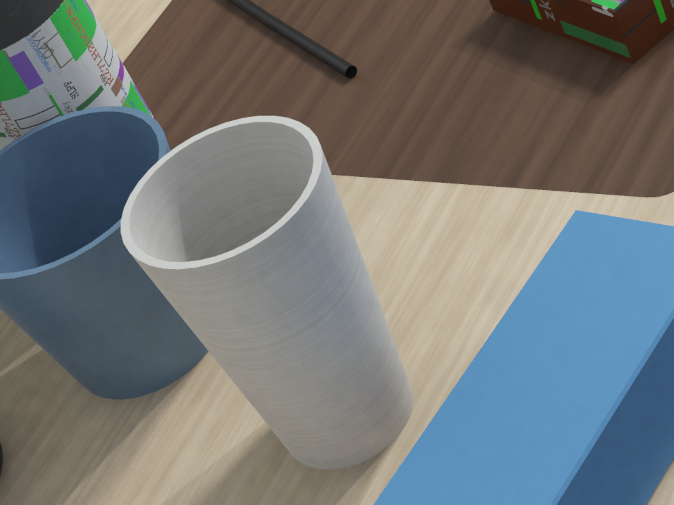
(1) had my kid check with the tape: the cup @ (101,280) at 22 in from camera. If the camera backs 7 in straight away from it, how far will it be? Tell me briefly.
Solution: Going by the figure you gave, it's 29 in.
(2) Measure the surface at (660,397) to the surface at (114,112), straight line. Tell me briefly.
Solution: Straight line: 8.3 in.
